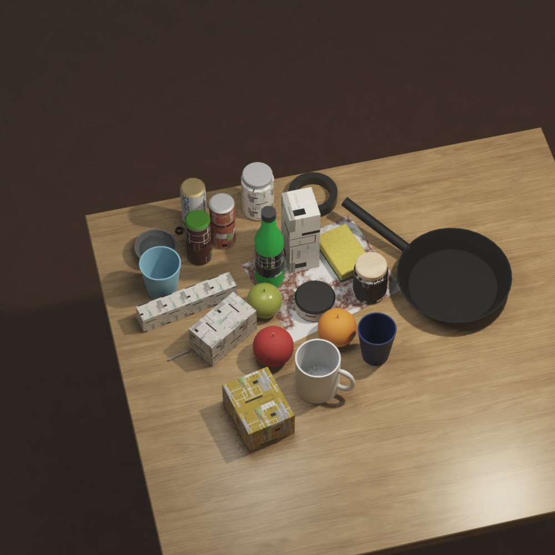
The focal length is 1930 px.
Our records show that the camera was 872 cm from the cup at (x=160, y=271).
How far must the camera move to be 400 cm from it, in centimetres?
472 cm.
